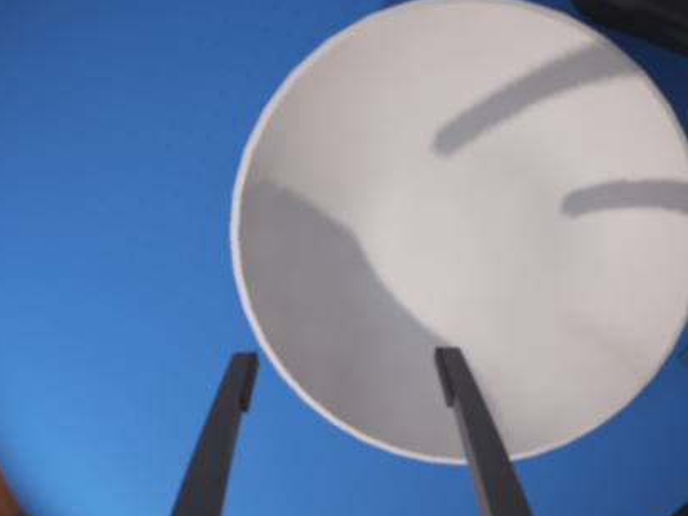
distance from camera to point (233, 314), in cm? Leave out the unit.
20
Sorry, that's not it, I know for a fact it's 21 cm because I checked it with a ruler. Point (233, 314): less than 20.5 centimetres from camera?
No.
